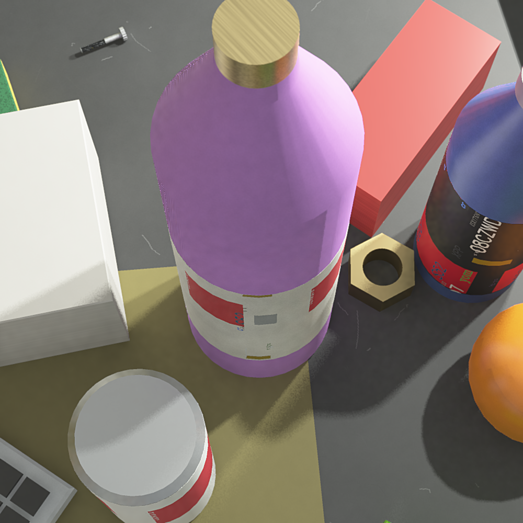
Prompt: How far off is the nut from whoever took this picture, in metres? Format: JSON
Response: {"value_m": 0.65}

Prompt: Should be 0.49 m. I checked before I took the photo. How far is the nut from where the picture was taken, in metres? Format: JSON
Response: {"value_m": 0.49}

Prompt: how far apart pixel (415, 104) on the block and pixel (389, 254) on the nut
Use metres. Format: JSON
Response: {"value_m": 0.07}

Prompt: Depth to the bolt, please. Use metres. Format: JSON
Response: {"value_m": 0.536}

